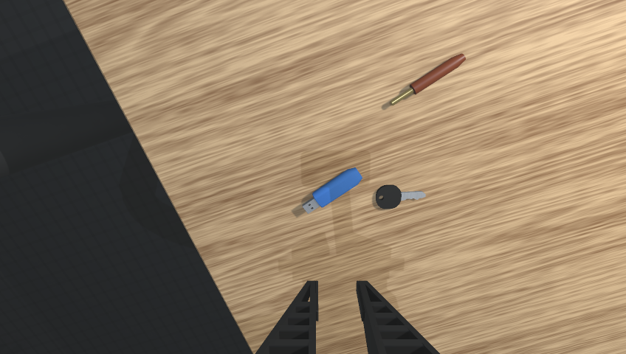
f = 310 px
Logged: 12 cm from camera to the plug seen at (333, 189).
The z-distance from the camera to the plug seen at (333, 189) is 12 cm.
